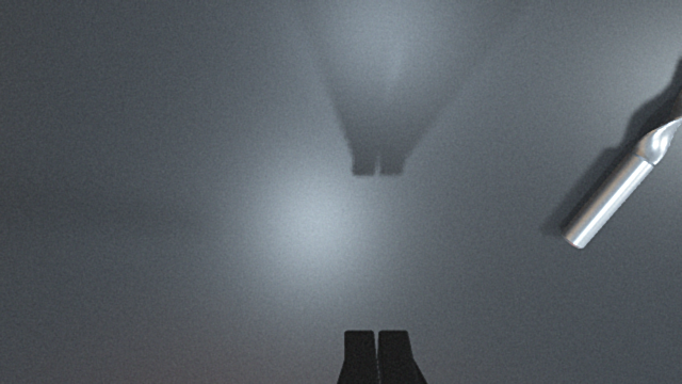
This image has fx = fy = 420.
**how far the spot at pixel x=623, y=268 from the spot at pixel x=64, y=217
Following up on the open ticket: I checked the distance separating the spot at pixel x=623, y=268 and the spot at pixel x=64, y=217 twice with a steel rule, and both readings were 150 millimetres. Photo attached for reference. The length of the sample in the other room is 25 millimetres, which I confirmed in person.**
150 millimetres

